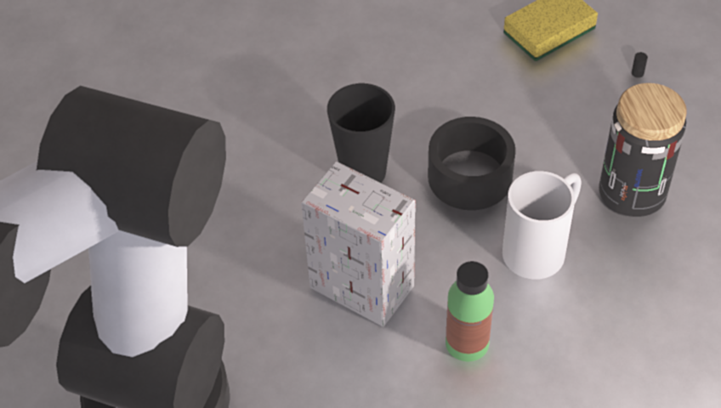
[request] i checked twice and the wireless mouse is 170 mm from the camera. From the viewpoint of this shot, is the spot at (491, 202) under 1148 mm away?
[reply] nope
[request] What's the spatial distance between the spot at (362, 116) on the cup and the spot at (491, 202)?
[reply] 169 mm
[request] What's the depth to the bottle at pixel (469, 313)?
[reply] 1182 mm
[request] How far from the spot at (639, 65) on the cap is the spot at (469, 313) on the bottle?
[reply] 447 mm
